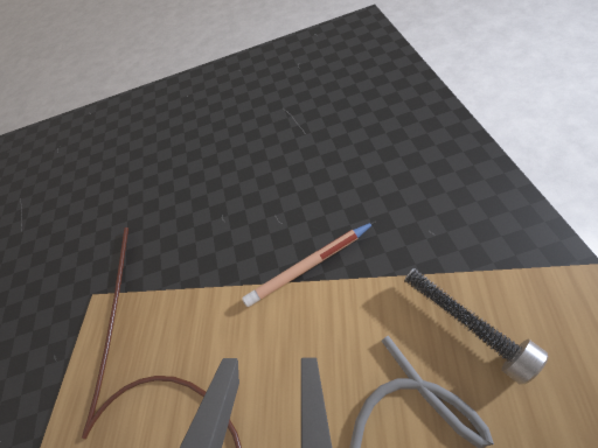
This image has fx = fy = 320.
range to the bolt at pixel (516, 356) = 17 cm
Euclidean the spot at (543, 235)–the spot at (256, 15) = 207 cm
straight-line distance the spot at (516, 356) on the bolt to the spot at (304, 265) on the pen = 13 cm
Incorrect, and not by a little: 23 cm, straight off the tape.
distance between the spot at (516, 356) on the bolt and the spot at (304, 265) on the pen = 23 cm
